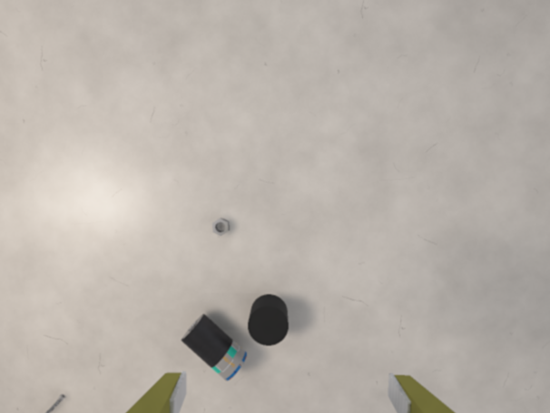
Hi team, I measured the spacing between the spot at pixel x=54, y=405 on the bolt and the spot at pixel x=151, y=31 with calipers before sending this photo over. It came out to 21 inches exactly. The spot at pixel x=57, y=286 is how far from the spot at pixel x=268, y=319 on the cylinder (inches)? Straight line: 11.8 inches.
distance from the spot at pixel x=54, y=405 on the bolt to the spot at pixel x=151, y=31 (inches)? I get 21 inches.
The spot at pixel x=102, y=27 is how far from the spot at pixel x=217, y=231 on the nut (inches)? I get 12 inches.
